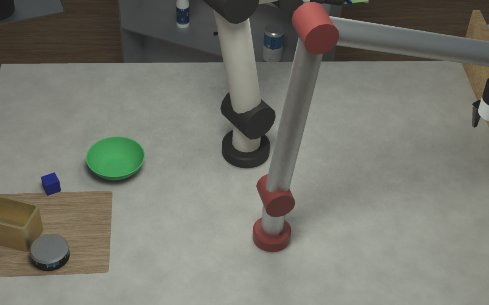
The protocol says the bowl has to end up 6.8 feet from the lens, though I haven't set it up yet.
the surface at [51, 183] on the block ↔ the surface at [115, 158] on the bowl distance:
0.6 feet.
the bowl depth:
6.7 feet.
